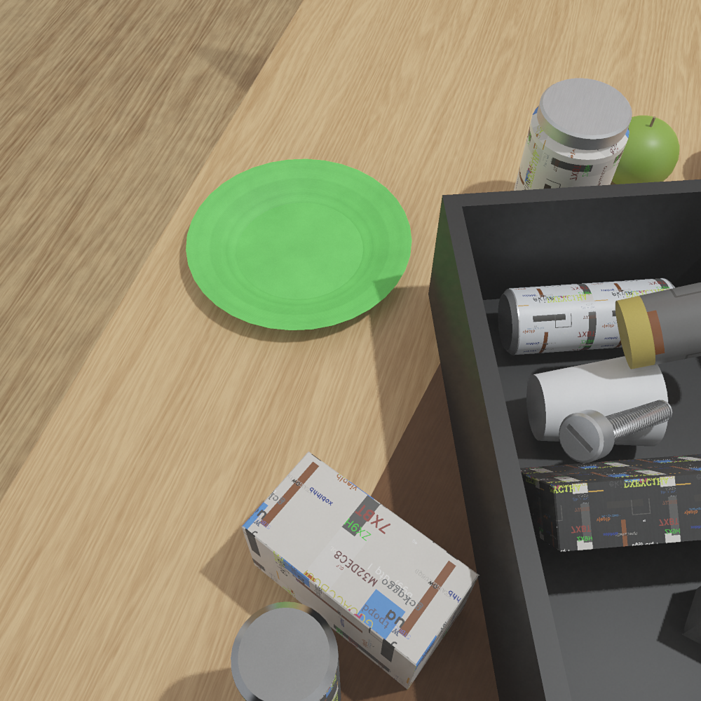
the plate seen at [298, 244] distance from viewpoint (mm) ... 687
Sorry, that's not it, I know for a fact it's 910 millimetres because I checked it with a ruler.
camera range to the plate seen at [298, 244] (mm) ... 910
